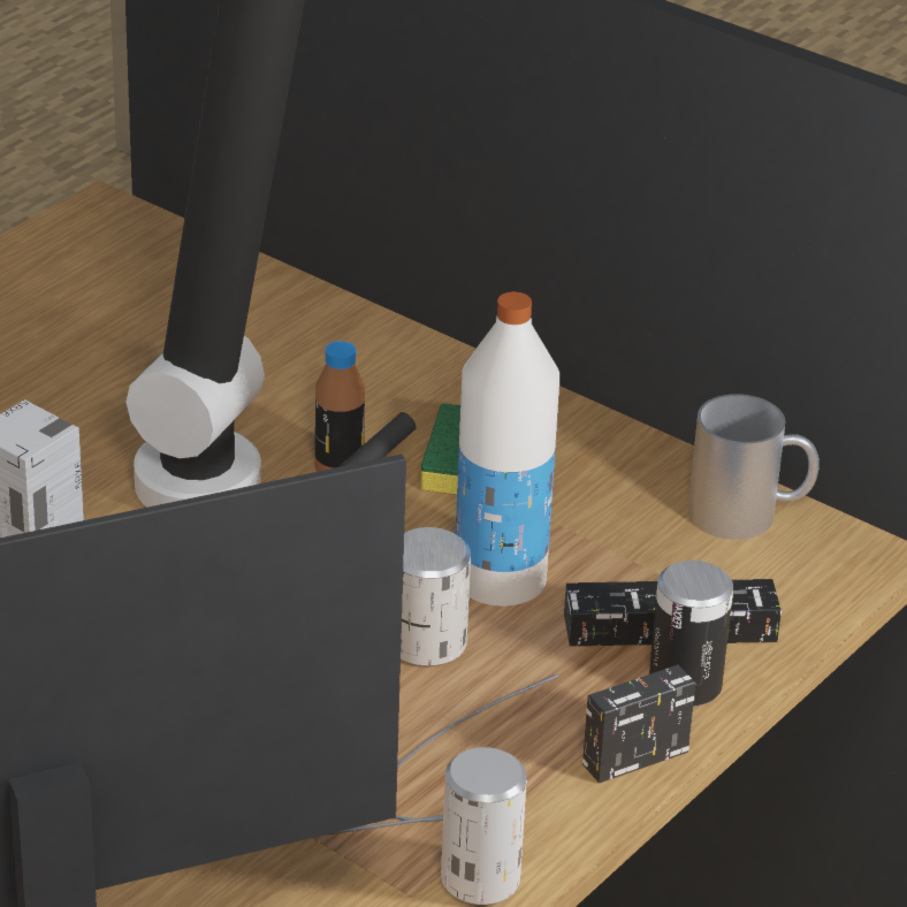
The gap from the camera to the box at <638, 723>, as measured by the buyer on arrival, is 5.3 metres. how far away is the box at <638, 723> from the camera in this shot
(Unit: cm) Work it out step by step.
Depth = 530.0 cm, as given
So the depth is 530.0 cm.
